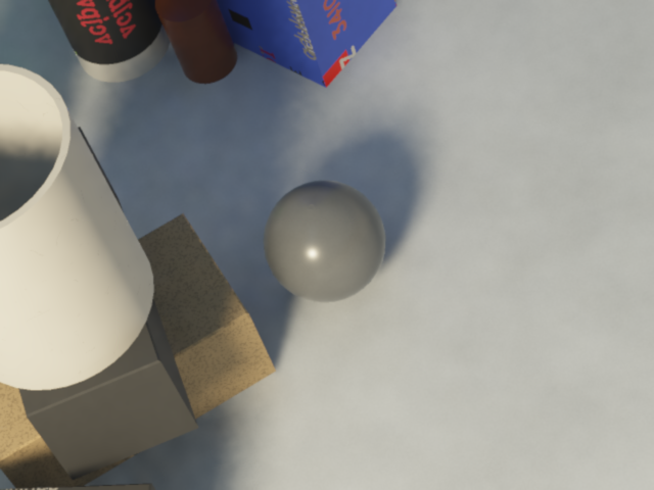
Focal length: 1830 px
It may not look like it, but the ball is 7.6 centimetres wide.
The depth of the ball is 112.1 centimetres.
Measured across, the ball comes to 7.6 centimetres.
